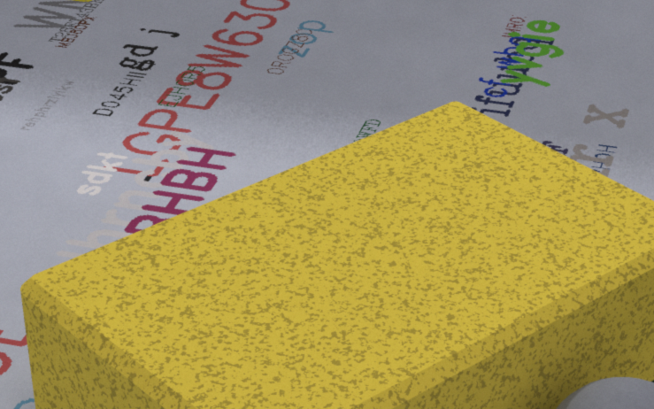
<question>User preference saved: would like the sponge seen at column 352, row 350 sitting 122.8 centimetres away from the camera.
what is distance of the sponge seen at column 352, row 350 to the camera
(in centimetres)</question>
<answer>About 25.3 centimetres</answer>
